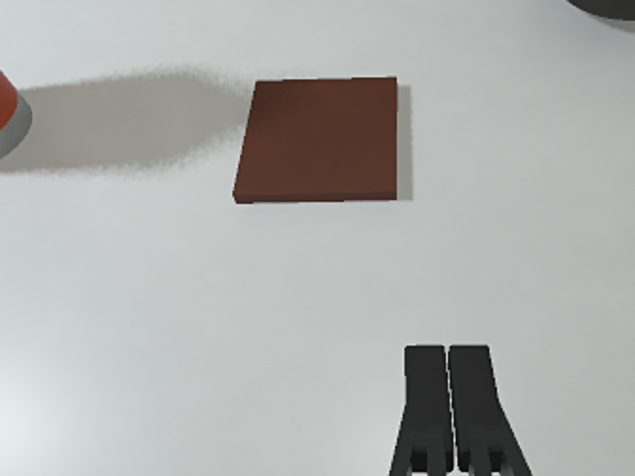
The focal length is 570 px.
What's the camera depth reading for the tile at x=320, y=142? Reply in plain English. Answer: 32.1 cm or so.
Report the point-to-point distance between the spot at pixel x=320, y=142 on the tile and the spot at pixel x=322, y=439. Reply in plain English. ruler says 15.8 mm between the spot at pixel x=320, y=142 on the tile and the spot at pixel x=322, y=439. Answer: About 15.8 cm, going by the photo. Is 15.8 mm a typo?
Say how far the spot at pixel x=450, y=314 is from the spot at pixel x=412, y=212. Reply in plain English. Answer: Roughly 6.1 cm in a straight line.
